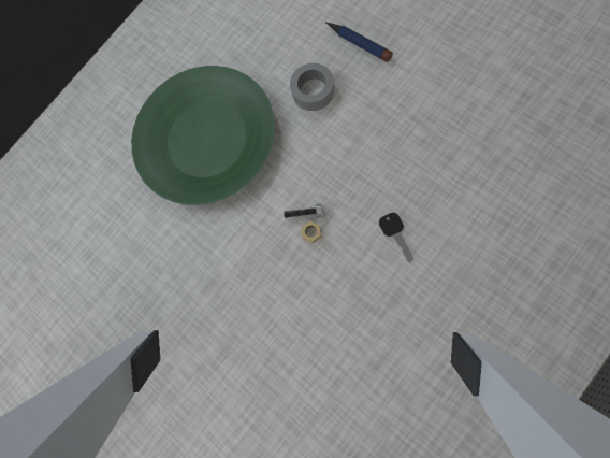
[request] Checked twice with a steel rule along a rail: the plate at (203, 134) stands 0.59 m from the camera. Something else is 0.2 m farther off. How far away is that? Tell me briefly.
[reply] That would be 0.79 m.
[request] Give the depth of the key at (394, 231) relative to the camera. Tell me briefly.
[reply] The scene depth at the key at (394, 231) is 0.52 m.
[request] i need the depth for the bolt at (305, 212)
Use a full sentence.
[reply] Measured from the camera, the bolt at (305, 212) is 0.54 m away.
